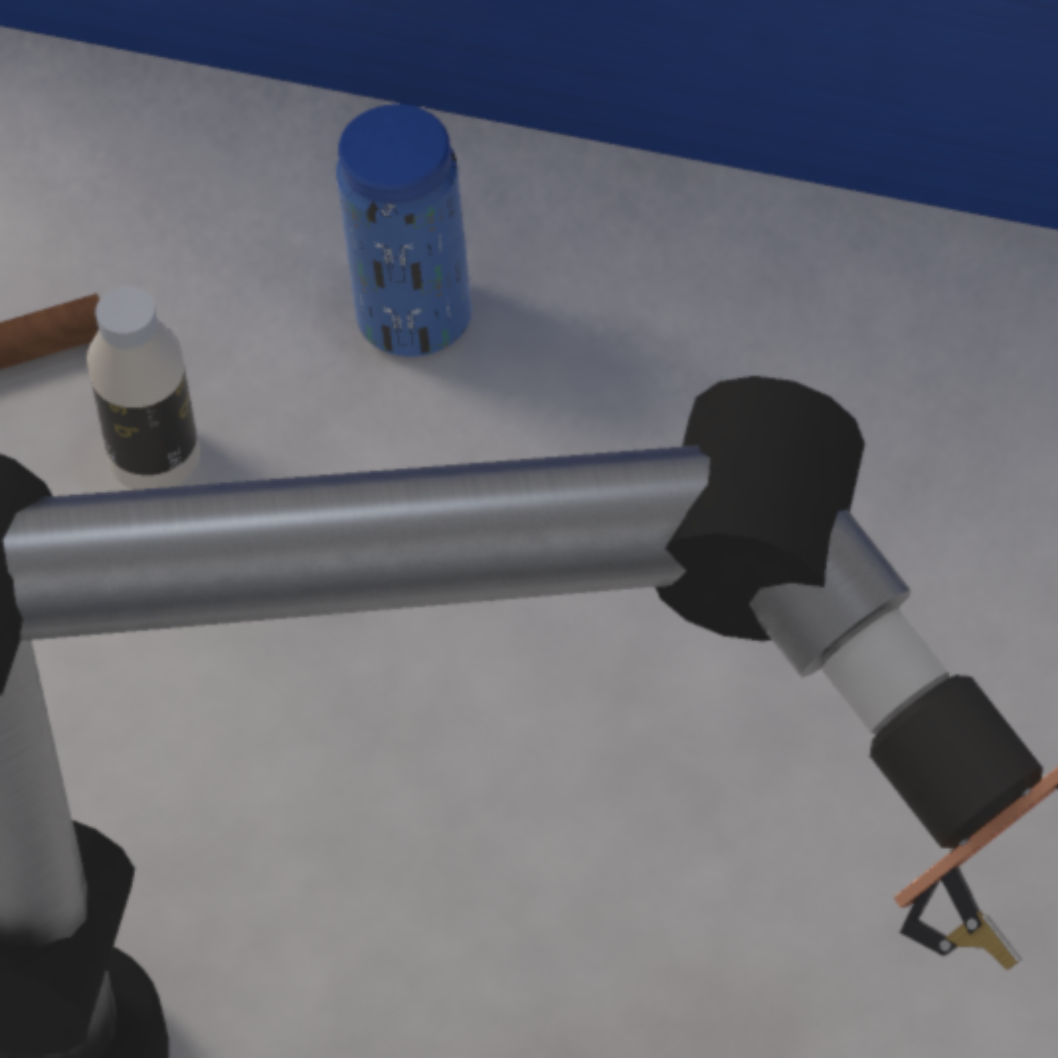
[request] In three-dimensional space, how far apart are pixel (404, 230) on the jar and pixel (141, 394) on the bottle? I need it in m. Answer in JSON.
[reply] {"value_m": 0.16}
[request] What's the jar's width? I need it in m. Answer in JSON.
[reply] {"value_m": 0.06}
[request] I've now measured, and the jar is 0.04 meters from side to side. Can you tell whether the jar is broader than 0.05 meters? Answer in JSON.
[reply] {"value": false}
